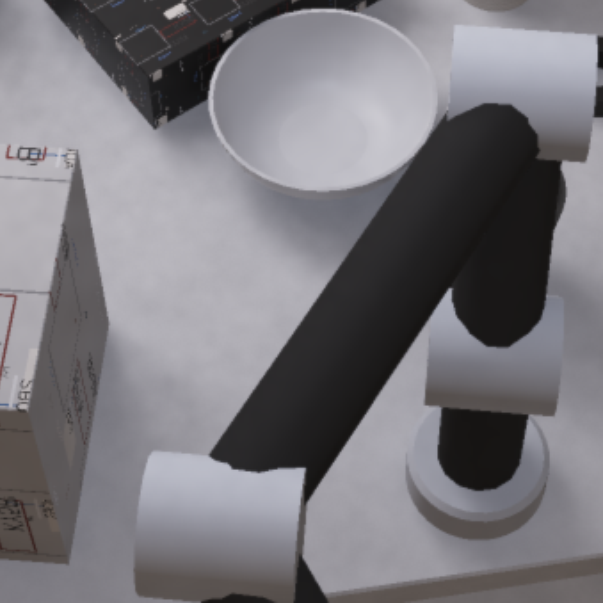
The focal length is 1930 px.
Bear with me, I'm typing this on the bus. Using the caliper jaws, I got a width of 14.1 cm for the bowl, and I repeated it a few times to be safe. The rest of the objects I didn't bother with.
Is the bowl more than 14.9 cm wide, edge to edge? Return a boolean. False
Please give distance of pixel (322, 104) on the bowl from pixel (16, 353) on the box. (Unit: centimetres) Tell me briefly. 36.8 cm
